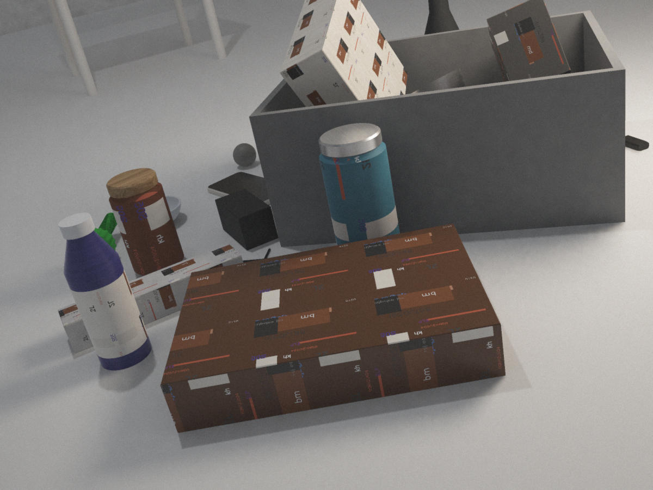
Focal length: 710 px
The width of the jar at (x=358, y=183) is 6.9cm.
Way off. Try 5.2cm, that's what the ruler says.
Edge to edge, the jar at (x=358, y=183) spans 5.2cm.
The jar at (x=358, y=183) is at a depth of 54.7cm.
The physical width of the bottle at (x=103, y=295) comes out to 3.9cm.
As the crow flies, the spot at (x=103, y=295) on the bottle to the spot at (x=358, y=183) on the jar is 20.6cm.
